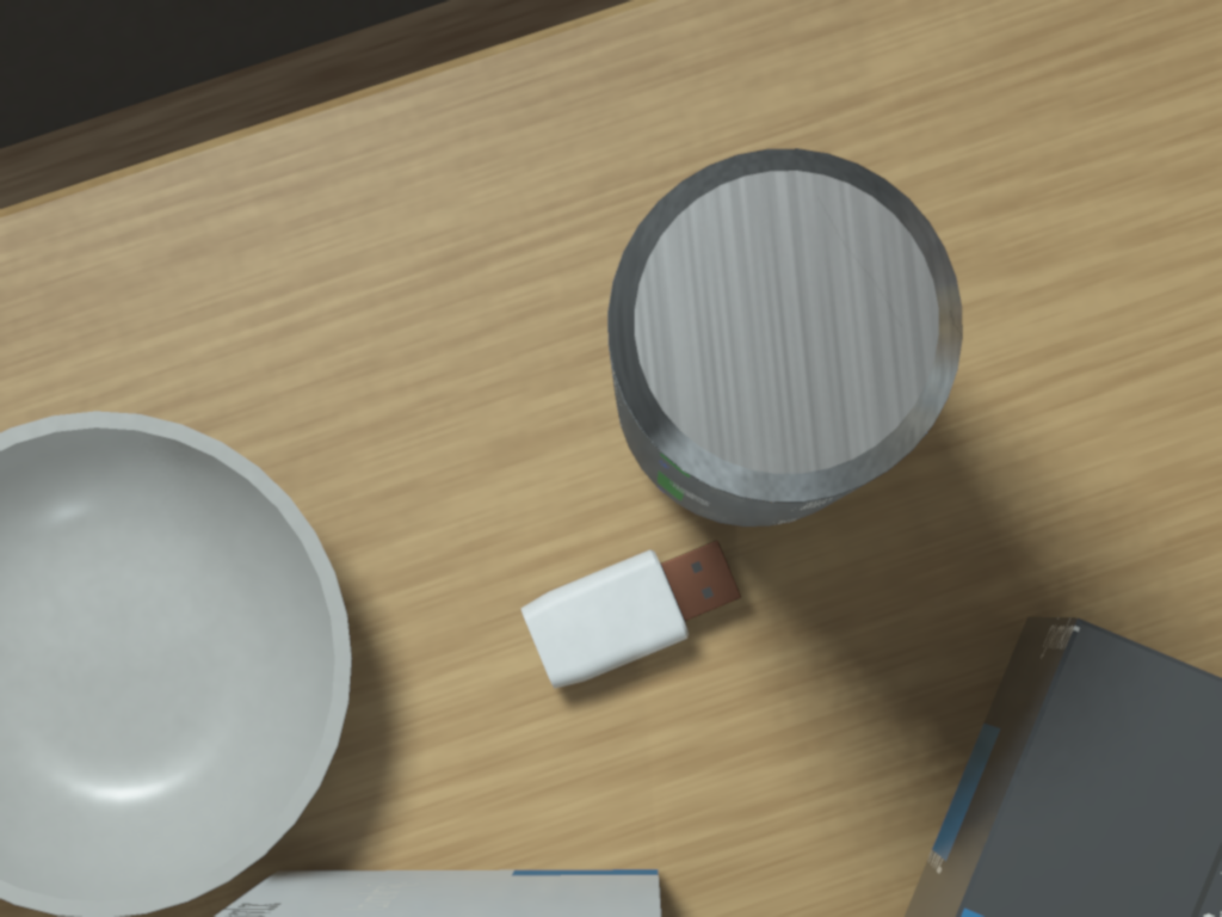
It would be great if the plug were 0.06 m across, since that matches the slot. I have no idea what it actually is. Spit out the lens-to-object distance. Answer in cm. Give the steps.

True span ~ 1.8 cm
Endpoints: (615, 565), (651, 652)
Span in the image = sqrt((651 - 615)**2 + (652 - 565)**2) = 94 px
Focal length ~ 2930 px
Distance from the camera = focal length * true span / span in the image = 2930 * 1.8 / 94 = 56.1 cm
